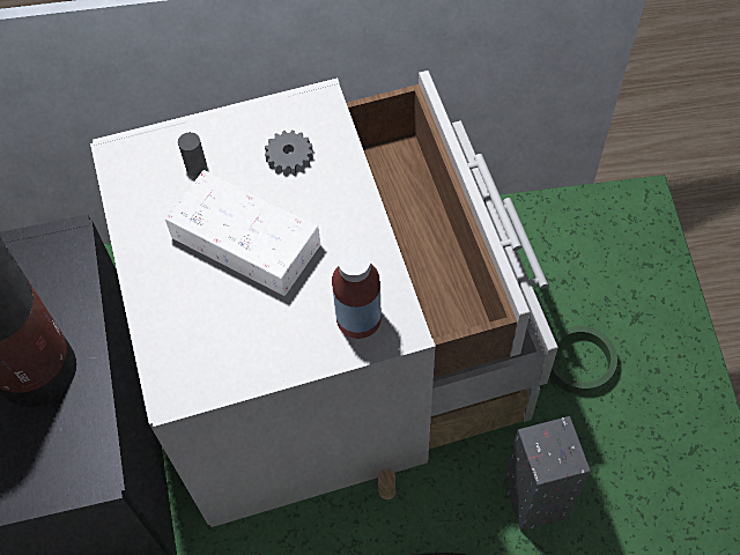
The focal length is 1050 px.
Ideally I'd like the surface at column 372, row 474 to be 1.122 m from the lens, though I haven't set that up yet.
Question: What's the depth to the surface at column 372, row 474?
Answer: About 1.377 m.

